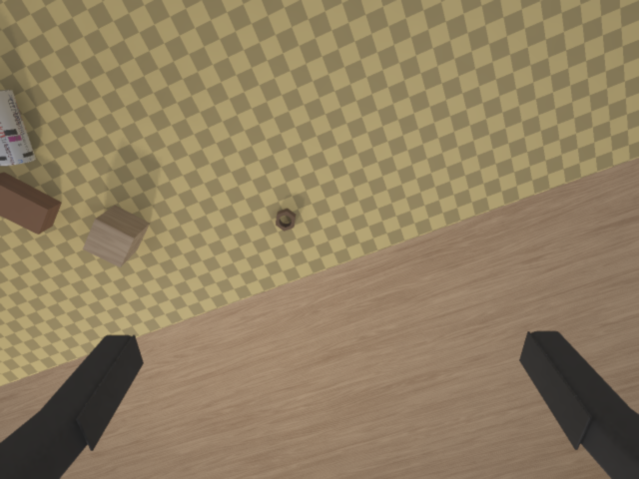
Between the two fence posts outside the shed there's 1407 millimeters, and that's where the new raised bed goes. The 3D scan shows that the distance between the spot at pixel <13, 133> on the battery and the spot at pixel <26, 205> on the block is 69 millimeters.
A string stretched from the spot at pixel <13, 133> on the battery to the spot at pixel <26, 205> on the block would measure 69 millimeters.
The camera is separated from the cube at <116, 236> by 359 millimeters.
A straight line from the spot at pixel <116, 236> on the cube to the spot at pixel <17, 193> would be 103 millimeters long.
